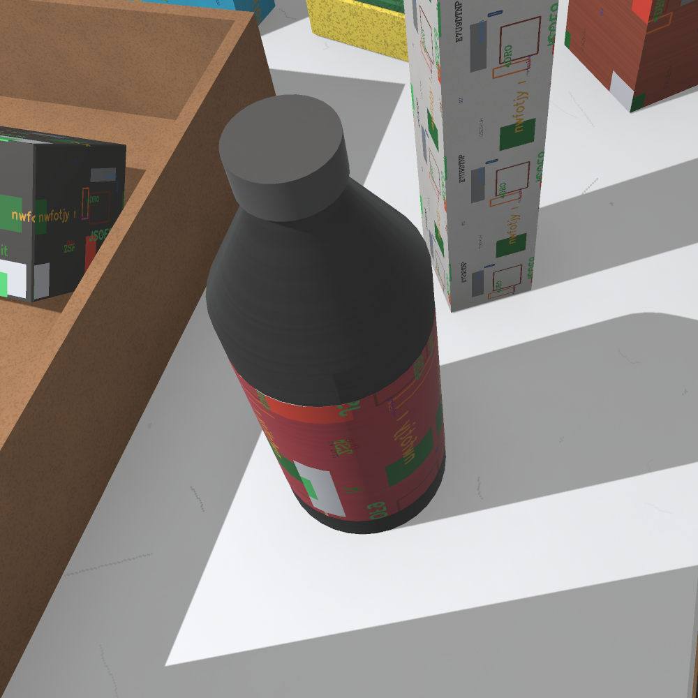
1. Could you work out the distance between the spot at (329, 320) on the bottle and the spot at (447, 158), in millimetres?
110 millimetres.
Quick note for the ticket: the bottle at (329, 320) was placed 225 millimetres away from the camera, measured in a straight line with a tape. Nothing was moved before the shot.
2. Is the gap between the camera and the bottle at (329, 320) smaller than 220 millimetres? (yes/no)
No.
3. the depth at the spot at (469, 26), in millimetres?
264 millimetres.
